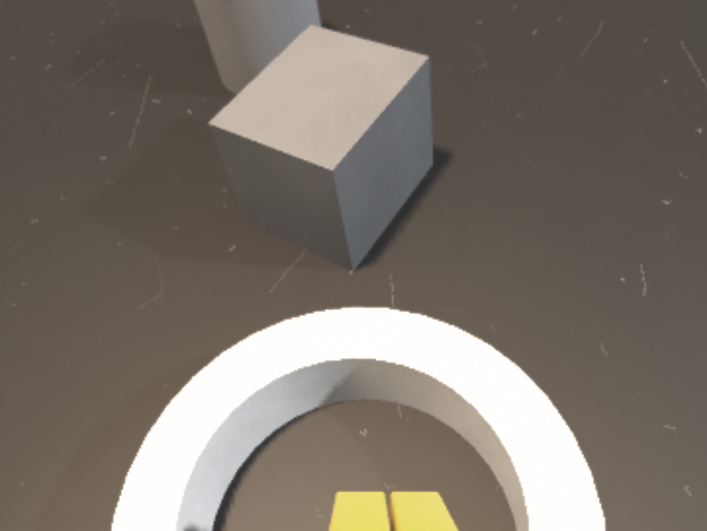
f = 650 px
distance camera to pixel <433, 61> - 26.9cm
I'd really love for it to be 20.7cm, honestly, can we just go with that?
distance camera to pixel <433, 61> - 26.9cm
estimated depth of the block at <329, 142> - 18cm
